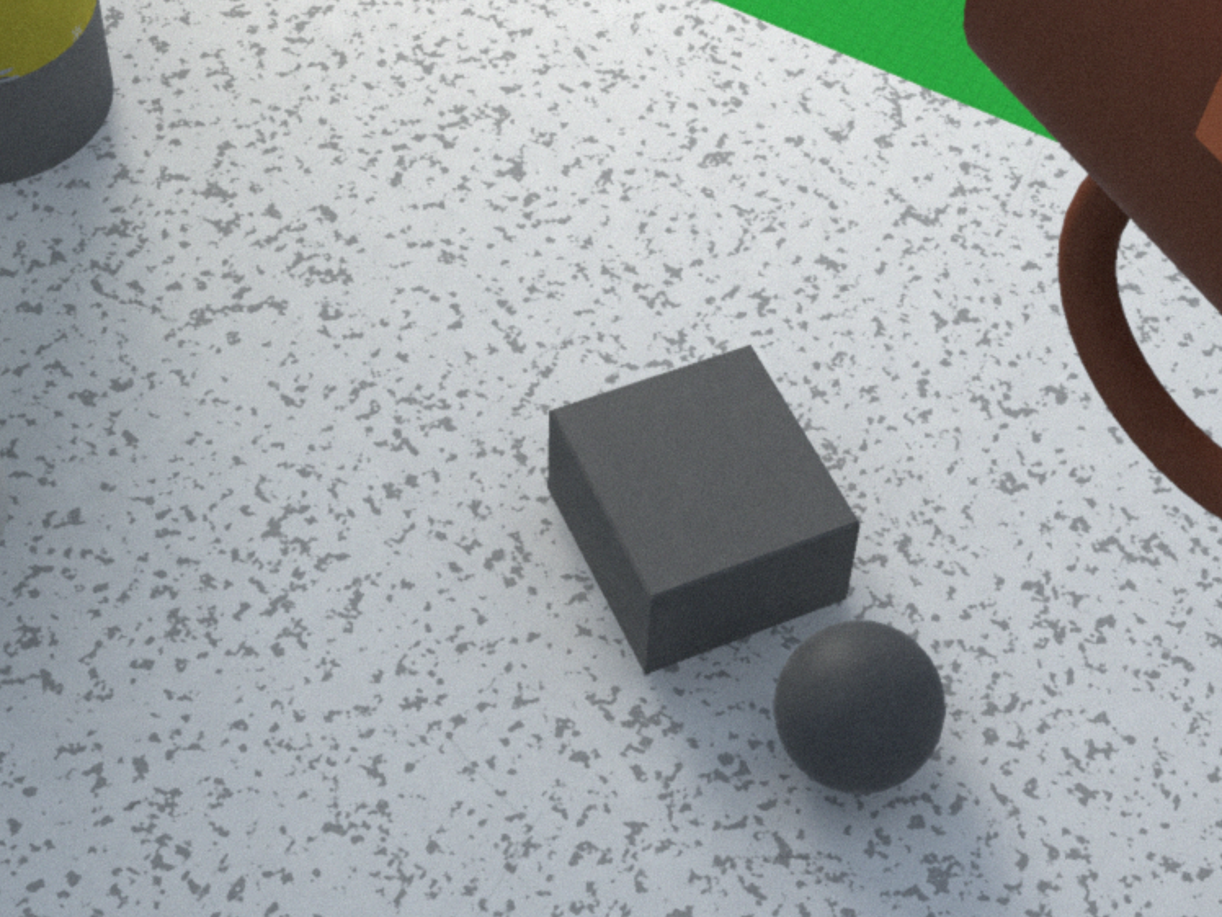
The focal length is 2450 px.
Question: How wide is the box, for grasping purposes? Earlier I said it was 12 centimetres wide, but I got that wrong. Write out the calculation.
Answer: Distance ≈ 64.1 cm
Opposite edges: (581, 548), (819, 459)
Size in pixels = √((819 − 581)² + (548 − 459)²) = 254 px
Physical size = distance × size in pixels / focal length = 64.1 × 254 / 2450 = 6.6 cm
